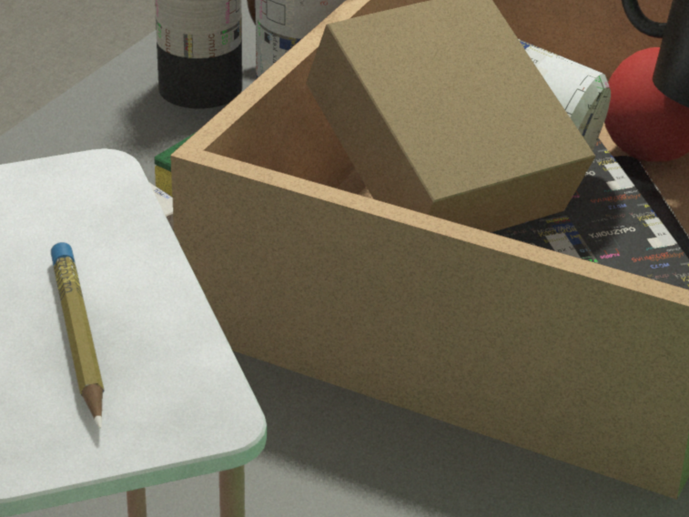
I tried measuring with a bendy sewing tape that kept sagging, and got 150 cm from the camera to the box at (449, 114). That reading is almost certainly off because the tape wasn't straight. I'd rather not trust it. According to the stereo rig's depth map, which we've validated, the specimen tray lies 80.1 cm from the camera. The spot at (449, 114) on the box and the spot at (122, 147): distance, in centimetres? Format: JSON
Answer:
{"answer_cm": 31.4}
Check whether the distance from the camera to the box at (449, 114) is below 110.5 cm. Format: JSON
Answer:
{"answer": true}
